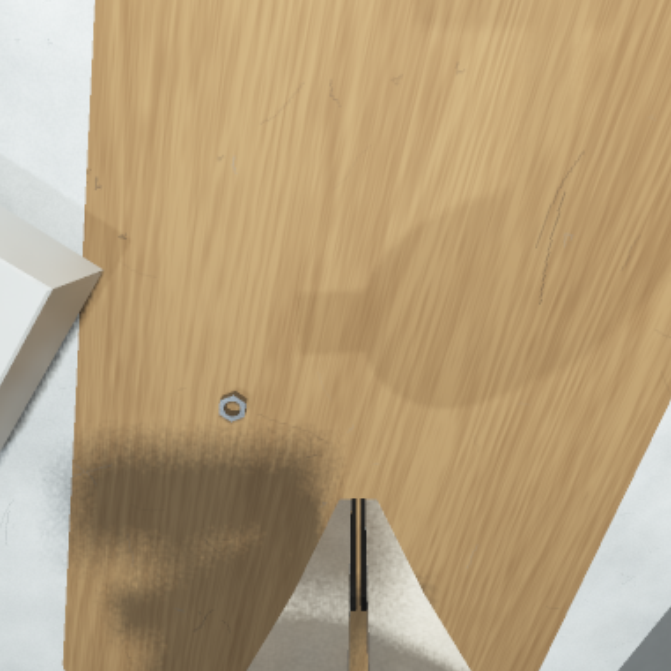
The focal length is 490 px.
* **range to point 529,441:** 19.9 cm
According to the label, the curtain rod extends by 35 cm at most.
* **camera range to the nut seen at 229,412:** 18.8 cm
